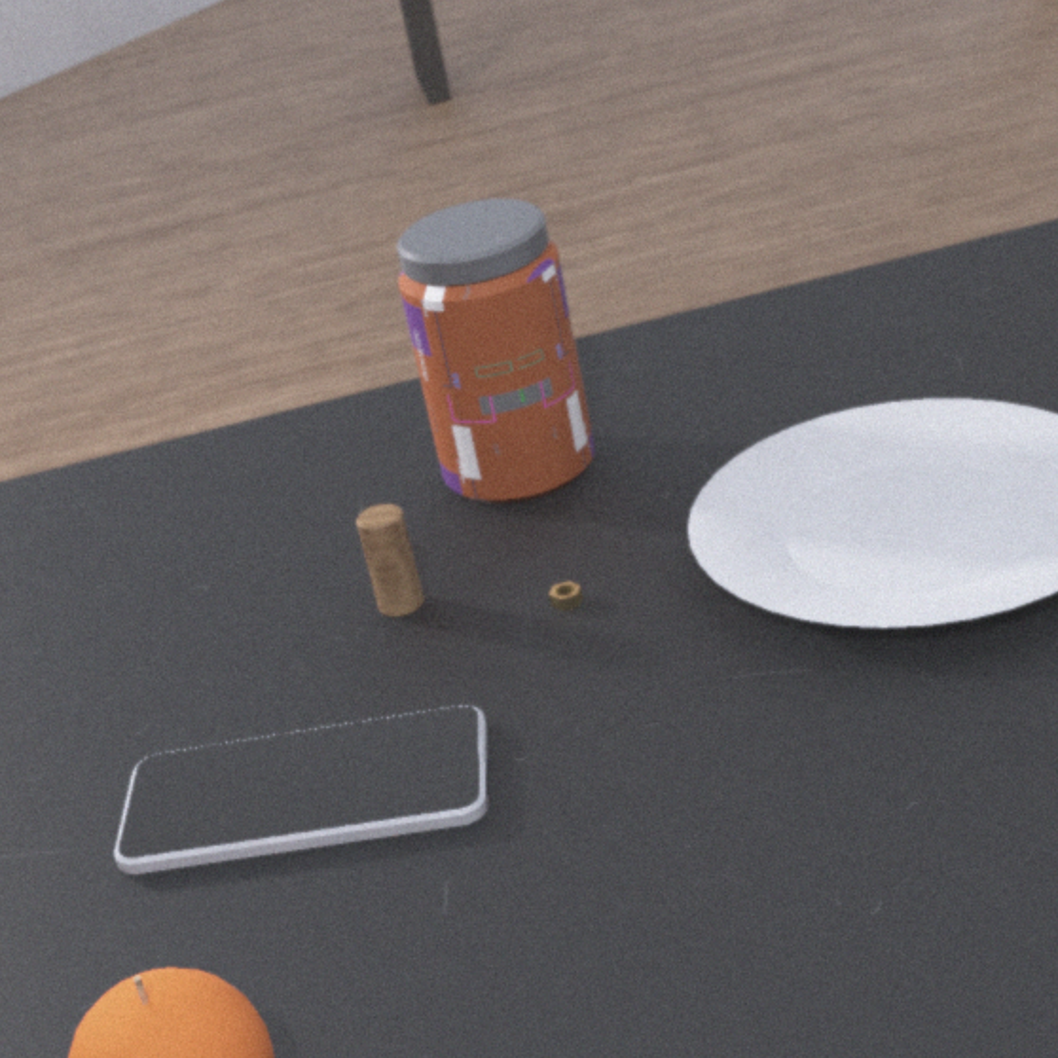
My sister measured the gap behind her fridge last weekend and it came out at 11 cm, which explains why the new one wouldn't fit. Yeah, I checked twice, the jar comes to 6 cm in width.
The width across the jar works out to 6 cm.
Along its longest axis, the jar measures 12 cm.
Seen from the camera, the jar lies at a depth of 76 cm.
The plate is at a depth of 72 cm.
